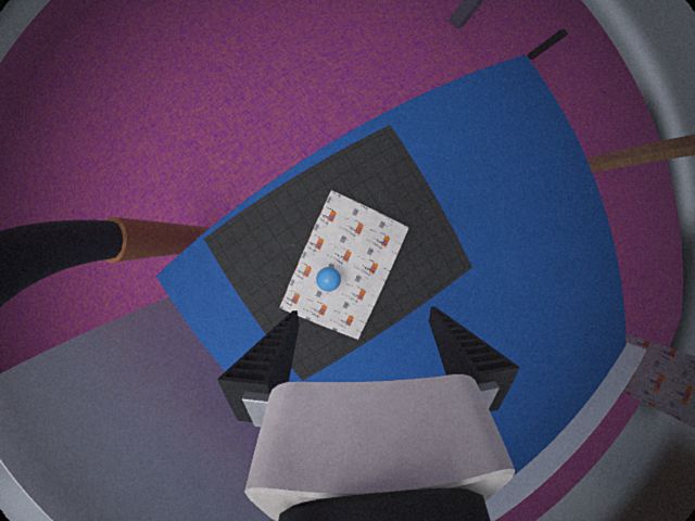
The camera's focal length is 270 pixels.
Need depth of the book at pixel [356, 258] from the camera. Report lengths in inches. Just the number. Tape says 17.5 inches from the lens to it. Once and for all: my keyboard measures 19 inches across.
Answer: 17.5
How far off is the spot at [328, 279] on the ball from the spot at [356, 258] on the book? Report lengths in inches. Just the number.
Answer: 2.7
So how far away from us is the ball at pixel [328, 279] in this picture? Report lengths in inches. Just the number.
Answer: 15.8
